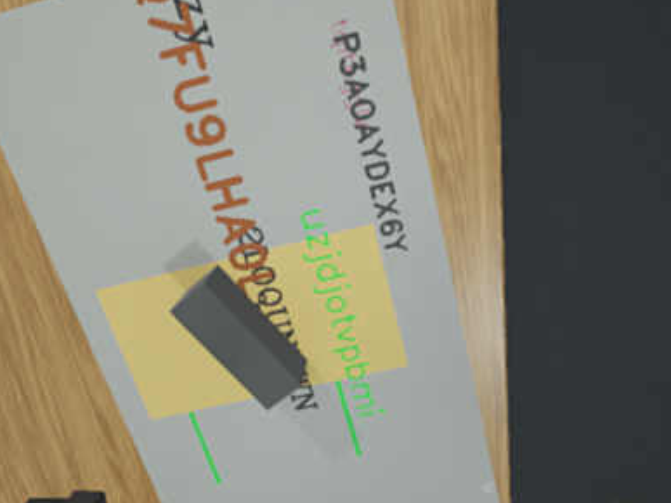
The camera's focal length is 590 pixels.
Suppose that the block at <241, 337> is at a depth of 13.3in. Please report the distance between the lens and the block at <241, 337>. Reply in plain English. The depth is 13.3in.
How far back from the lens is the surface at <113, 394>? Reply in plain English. The camera is 15.5in from the surface at <113, 394>.
